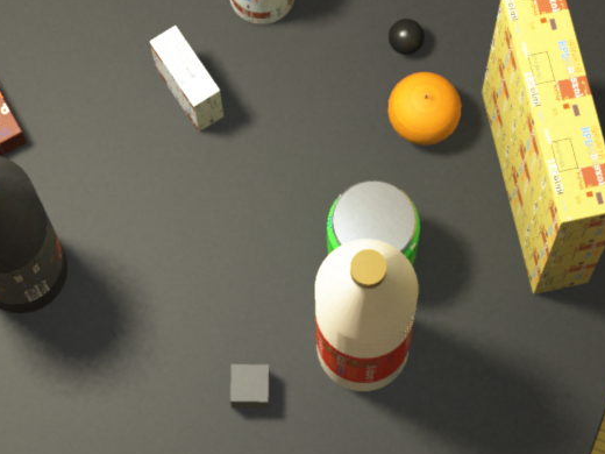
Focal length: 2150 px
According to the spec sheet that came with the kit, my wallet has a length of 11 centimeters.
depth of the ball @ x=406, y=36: 210 centimeters
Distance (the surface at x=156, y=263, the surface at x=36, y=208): 24 centimeters
